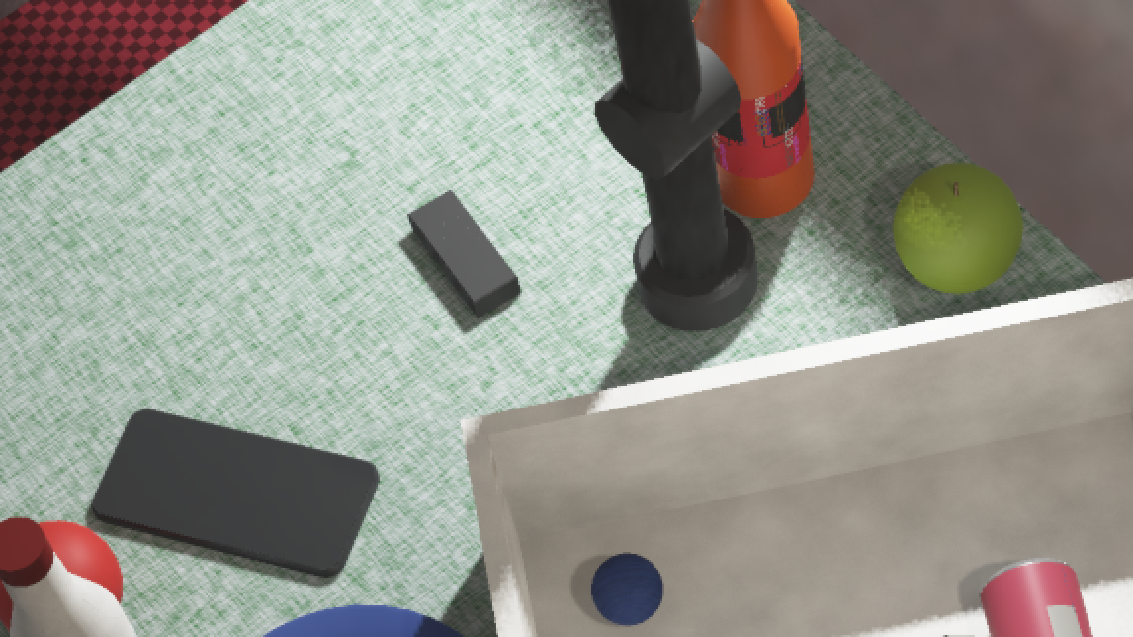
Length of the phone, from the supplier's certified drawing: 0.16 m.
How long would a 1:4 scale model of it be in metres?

0.04

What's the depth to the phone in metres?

1.86

